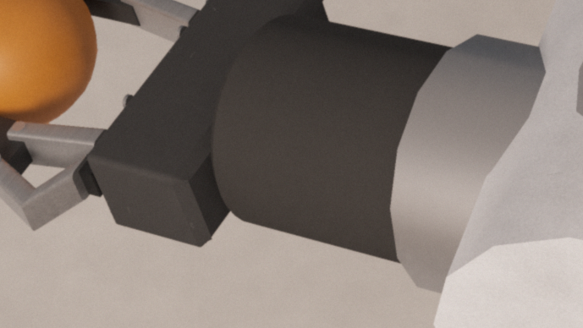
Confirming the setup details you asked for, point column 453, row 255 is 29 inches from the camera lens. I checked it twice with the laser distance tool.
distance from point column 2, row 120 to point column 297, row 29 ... 4 inches
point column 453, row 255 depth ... 29 inches
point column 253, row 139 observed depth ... 30 inches
